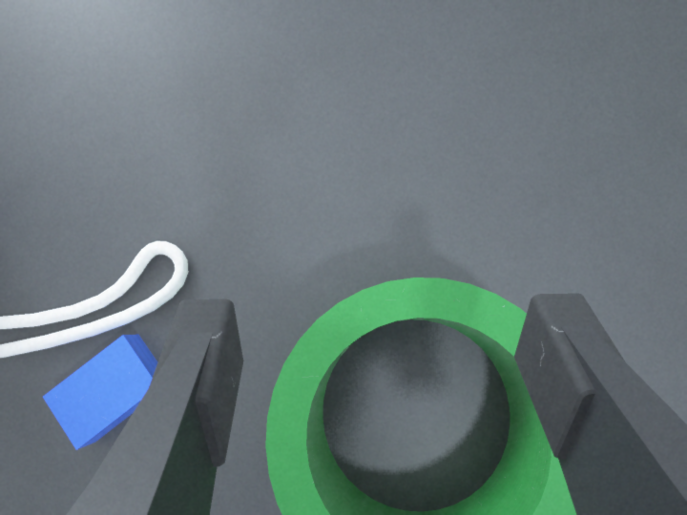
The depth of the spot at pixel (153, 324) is 215 mm.
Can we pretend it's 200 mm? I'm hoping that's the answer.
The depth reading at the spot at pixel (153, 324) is 215 mm.
